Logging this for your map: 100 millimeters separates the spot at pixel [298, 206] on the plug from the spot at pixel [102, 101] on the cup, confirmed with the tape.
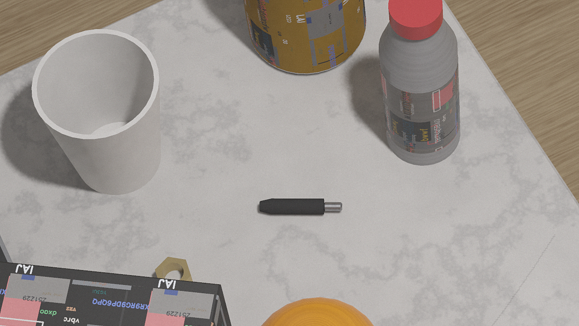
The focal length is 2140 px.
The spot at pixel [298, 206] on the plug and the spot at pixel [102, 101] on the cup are 100 millimeters apart.
